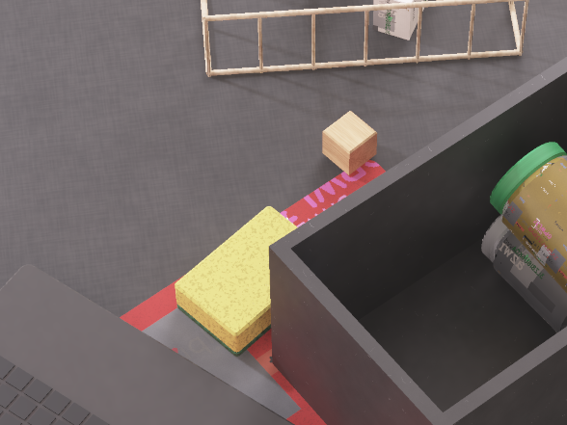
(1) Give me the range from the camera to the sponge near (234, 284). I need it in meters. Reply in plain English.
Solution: Along the camera's viewing axis, the sponge near (234, 284) is 1.7 meters out.
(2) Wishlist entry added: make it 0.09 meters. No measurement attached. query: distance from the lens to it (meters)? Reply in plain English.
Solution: Measured from the camera, the sponge near (234, 284) is 1.7 meters away.
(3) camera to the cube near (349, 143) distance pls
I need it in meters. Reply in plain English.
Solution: The z-distance from the camera to the cube near (349, 143) is 1.78 meters.
